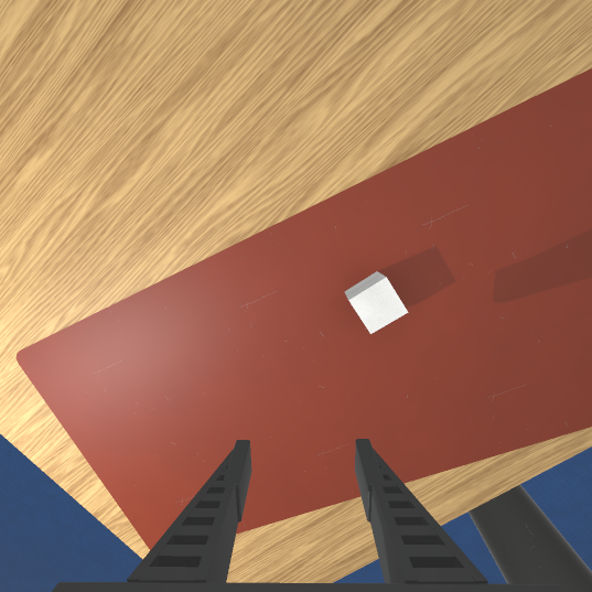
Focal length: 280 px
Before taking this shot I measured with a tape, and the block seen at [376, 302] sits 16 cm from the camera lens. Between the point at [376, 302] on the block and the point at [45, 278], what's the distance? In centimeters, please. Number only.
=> 22.6
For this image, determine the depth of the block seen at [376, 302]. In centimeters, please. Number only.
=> 16
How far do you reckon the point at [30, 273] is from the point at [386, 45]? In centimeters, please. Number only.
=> 26.8
